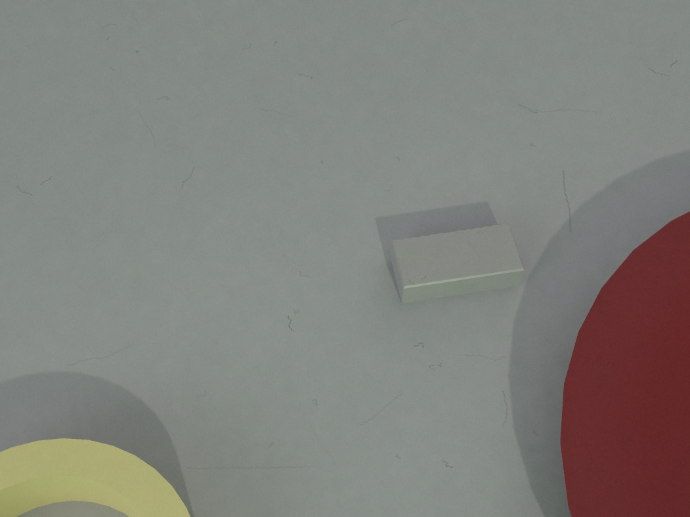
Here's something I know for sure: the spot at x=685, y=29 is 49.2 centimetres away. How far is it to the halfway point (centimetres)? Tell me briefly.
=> It works out to 24.6 centimetres.
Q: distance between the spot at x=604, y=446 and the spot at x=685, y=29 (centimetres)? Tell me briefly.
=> It comes to 24.4 centimetres.
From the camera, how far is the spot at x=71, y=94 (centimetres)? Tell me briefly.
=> It's 46.6 centimetres away.
